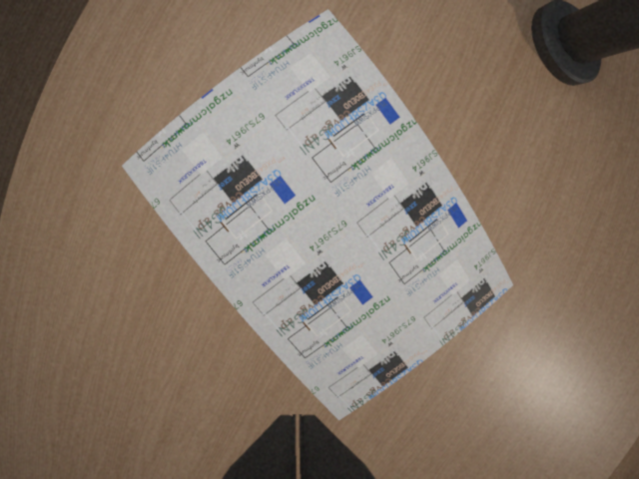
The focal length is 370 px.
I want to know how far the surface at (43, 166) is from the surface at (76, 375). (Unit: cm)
About 19.9 cm.

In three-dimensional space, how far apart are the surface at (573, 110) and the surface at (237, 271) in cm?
About 36.3 cm.

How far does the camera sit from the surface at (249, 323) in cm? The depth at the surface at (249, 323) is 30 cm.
30 cm.

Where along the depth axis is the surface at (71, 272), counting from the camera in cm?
About 27.4 cm.

